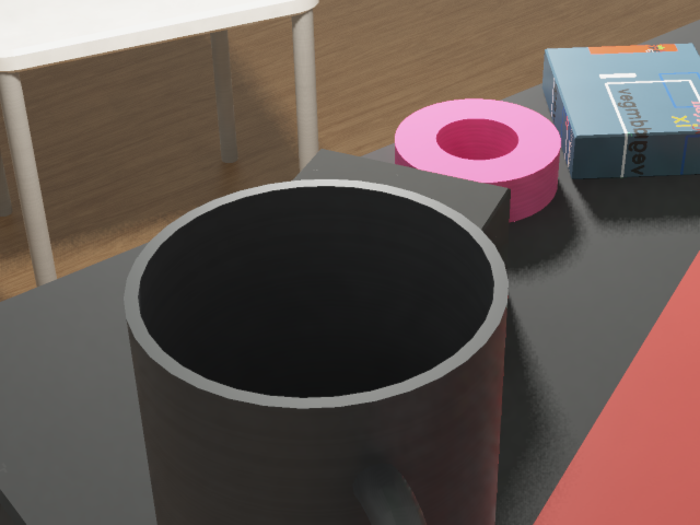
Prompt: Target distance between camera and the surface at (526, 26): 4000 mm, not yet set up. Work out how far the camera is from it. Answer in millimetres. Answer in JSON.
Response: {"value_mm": 2648}

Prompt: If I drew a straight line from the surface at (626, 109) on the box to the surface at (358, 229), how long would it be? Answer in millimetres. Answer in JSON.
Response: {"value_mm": 242}

